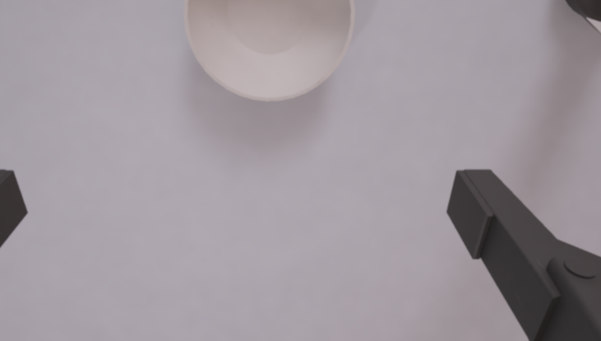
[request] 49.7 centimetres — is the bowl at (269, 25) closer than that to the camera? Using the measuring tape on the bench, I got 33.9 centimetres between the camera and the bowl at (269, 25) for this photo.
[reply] yes
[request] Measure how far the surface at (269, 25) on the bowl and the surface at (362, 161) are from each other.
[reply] 14.8 centimetres
